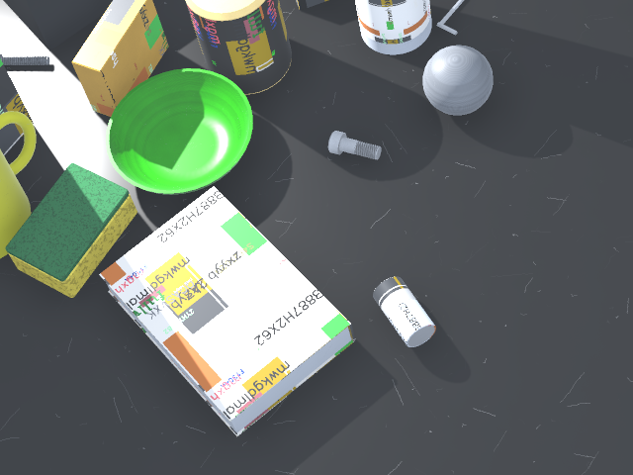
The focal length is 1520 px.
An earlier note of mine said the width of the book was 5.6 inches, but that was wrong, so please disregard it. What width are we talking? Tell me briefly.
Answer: Probably around 4.8 inches.
